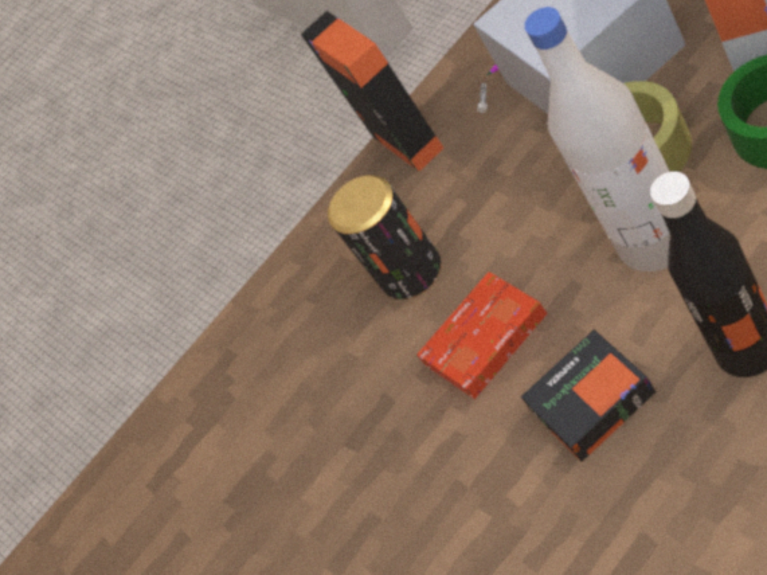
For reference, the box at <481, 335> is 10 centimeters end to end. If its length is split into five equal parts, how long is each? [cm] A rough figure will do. 2 centimeters
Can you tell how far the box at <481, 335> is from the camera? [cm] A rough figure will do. 131 centimeters
